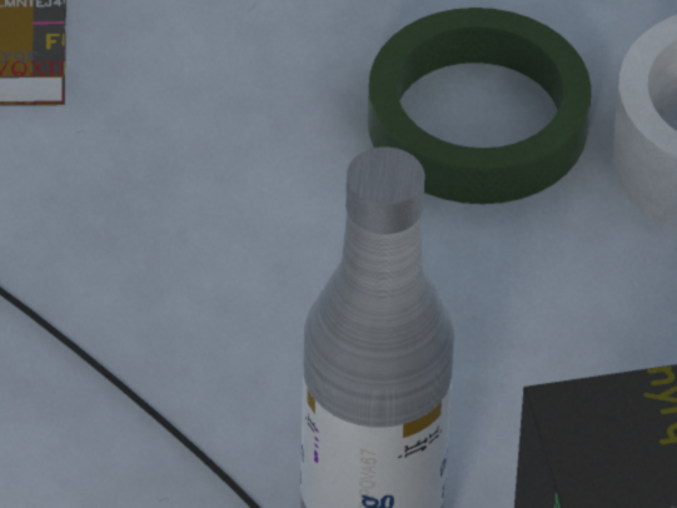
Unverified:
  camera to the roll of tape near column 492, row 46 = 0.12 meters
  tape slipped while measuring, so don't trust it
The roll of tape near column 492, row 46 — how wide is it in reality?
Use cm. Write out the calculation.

Distance from the camera: about 200.1 cm
Opposite edges: (368, 101), (590, 109)
Size in pixels = sqrt((590 - 368)^2 + (109 - 101)^2) = 222 px
Focal length: about 4410 px
Actual size = distance from the camera * size in pixels / focal length = 200.1 * 222 / 4410 = 10.1 cm
